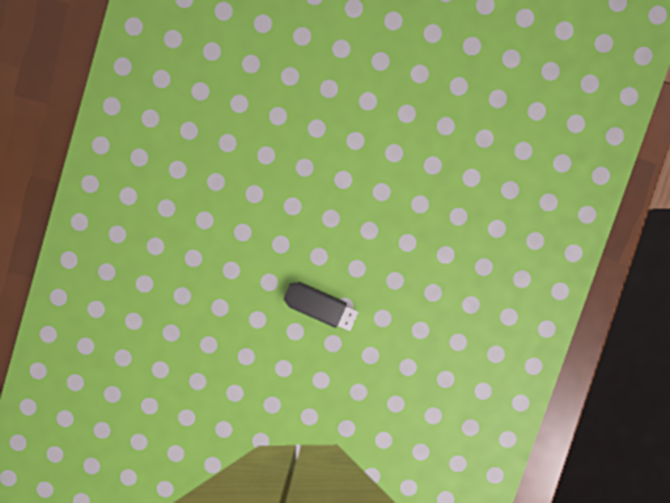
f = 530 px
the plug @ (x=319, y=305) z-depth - 35.9 centimetres
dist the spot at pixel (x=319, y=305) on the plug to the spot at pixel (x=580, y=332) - 18 centimetres
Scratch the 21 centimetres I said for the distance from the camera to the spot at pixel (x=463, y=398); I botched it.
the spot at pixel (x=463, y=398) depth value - 36.9 centimetres
